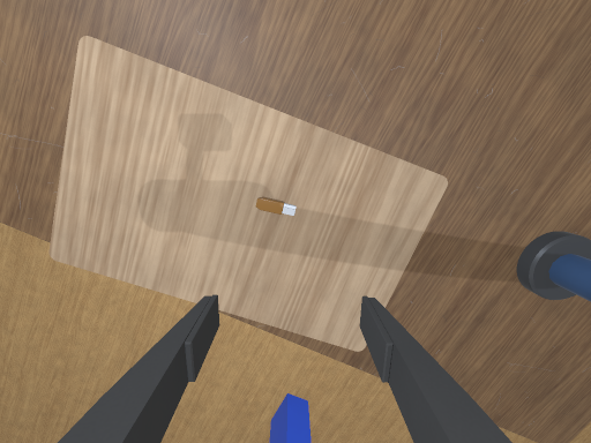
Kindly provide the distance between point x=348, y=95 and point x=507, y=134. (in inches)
~7.7 inches
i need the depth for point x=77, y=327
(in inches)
~53.9 inches
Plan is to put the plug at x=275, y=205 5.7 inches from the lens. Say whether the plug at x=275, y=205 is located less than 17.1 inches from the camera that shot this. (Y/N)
Y
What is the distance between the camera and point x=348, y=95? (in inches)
~11.3 inches
